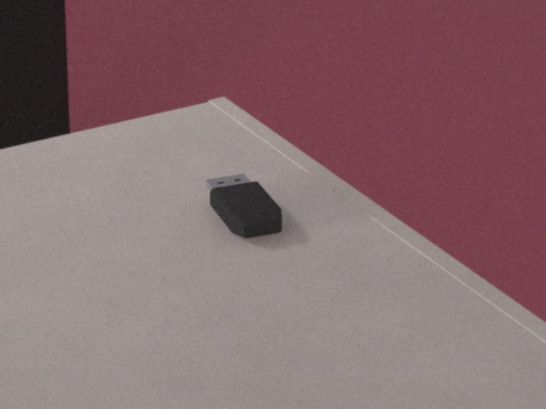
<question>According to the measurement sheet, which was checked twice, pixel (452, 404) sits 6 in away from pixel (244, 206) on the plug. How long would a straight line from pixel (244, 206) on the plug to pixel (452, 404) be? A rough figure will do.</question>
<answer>That's given as 6 in.</answer>
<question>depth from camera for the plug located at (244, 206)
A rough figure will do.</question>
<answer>It's 27 in away.</answer>
